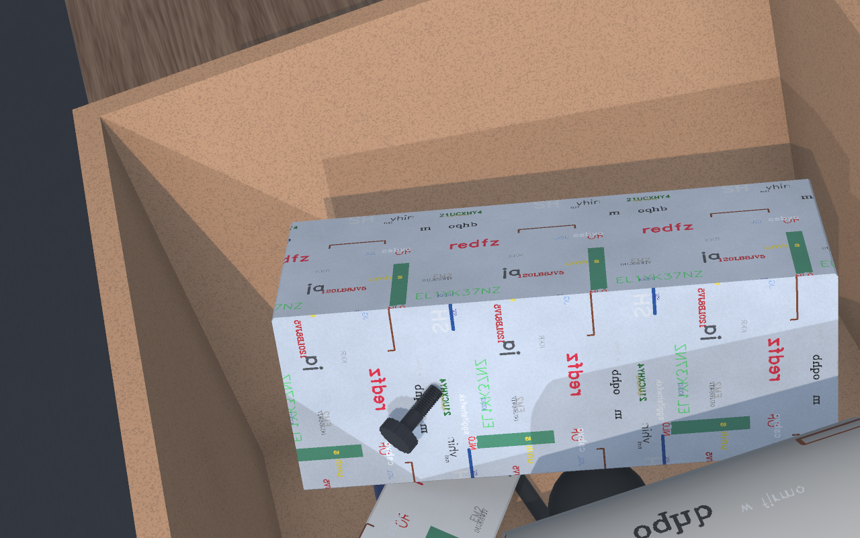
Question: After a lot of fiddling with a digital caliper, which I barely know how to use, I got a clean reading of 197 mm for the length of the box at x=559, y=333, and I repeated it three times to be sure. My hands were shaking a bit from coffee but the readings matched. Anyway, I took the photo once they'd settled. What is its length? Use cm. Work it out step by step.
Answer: Physical span = 19.7 cm (as stated)
No estimate is needed, so the answer is 19.7 cm.
